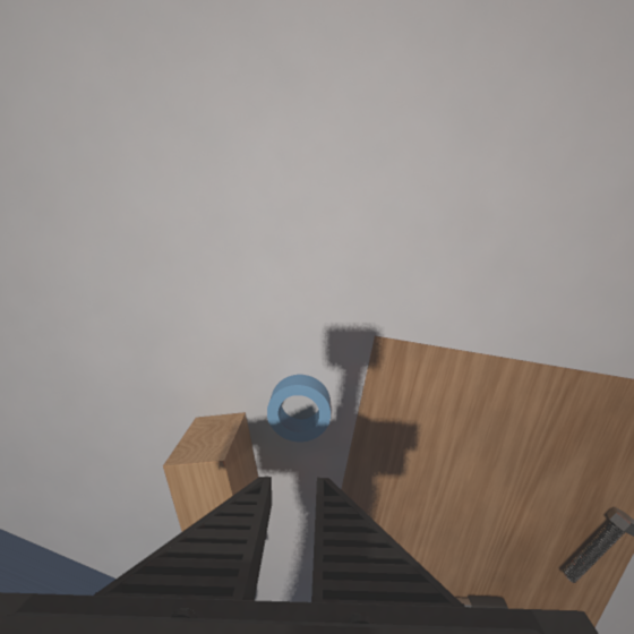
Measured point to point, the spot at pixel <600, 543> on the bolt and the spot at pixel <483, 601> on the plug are 4.5 in apart.
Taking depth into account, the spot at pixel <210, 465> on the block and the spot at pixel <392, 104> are 10.5 in apart.
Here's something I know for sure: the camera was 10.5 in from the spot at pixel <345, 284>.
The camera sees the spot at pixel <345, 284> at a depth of 10.5 in.
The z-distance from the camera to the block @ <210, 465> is 9.5 in.
